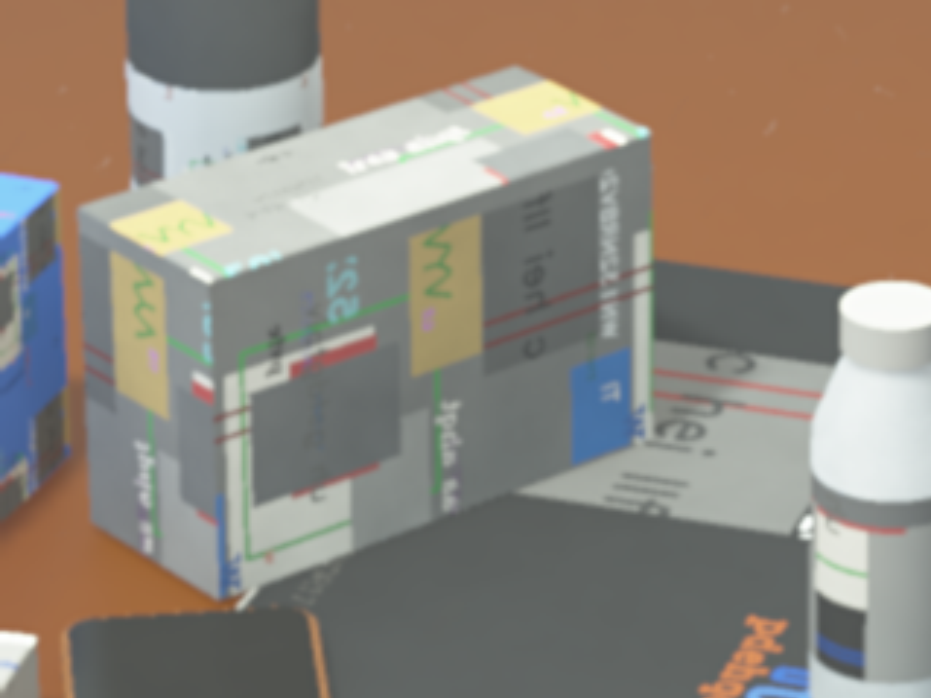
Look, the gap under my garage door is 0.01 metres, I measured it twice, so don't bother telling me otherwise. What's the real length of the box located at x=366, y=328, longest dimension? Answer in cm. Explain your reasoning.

Distance from the camera ≈ 195.4 cm
Edge pixels: (88, 423), (649, 242)
Size in pixels = √((649 − 88)² + (423 − 242)²) = 589 px
Focal length ≈ 6410 px
True size = distance from the camera × size in pixels / focal length = 195.4 × 589 / 6410 = 18.0 cm
